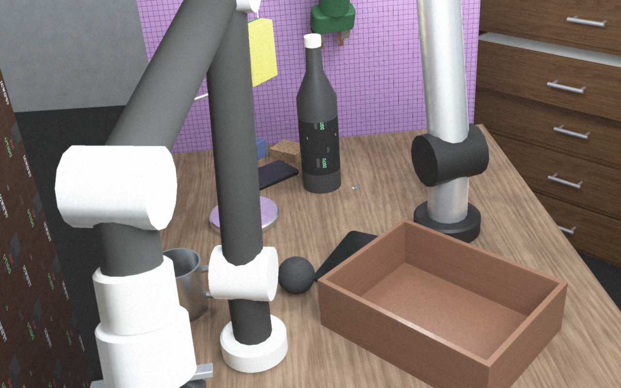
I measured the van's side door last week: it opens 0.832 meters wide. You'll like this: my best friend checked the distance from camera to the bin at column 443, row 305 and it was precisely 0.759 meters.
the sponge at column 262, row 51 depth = 0.856 meters.
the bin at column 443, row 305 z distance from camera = 0.759 meters.
